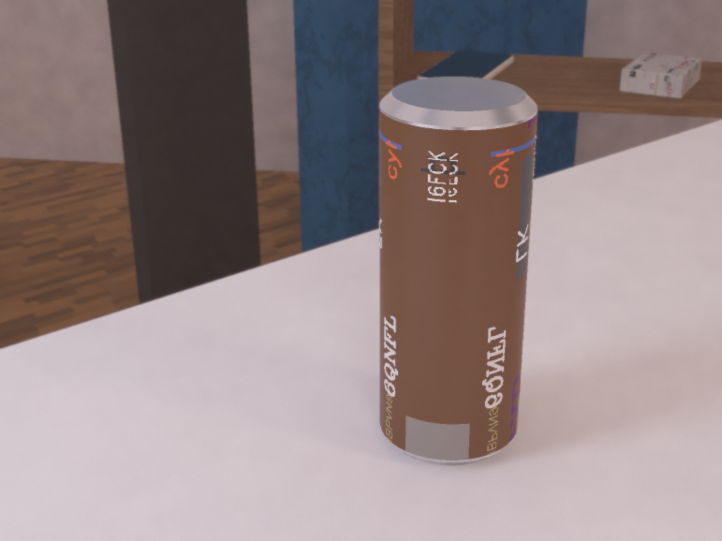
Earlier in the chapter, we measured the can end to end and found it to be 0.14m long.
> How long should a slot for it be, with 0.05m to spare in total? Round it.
It works out to 0.19m.
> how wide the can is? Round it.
0.05m wide.
